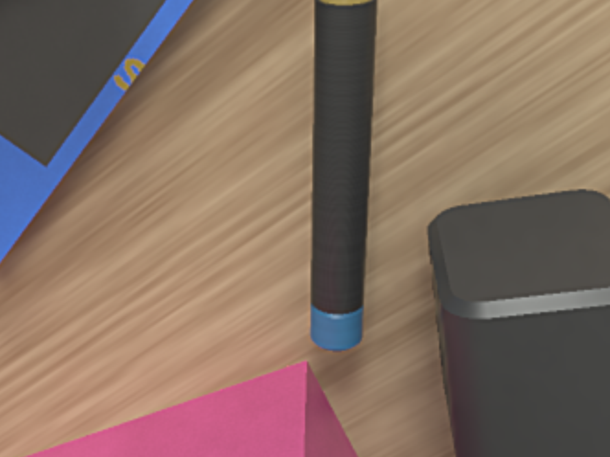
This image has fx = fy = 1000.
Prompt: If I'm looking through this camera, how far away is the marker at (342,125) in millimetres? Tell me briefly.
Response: Maybe 200mm.

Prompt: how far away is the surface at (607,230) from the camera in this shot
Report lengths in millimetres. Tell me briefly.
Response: About 199mm.

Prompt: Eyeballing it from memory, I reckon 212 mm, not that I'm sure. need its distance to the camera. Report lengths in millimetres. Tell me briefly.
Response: Estimated at 199mm.

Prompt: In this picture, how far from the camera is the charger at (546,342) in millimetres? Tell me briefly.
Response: The depth is 184mm.

